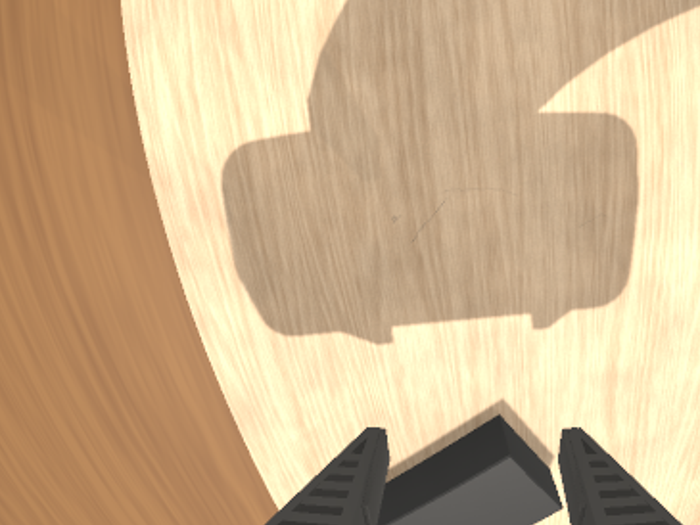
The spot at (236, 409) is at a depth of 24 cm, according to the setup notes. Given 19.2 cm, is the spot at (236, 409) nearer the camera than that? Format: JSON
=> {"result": false}
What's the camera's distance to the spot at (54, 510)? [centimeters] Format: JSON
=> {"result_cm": 29.9}
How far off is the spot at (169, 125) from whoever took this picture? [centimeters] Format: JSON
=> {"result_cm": 19.3}
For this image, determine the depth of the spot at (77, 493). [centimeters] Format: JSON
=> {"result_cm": 28.6}
